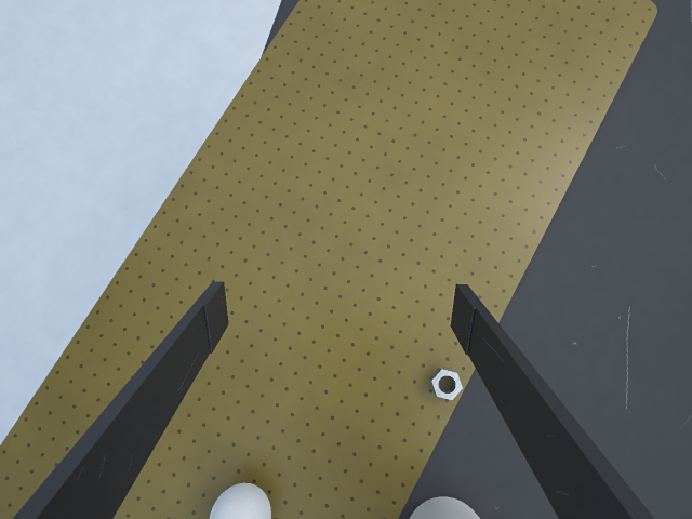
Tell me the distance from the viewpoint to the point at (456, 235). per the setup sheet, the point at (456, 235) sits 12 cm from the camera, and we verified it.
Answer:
12 cm
